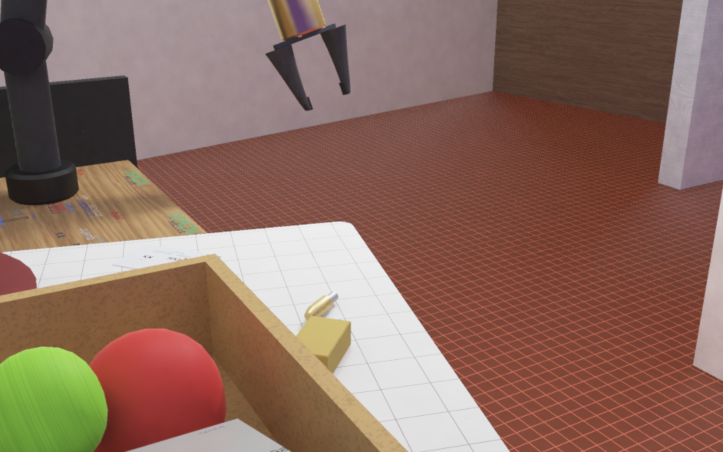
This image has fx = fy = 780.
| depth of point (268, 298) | 0.645 m |
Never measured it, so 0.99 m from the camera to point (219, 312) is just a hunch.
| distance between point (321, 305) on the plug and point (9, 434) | 0.302 m |
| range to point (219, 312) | 0.519 m |
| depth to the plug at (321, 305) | 0.61 m |
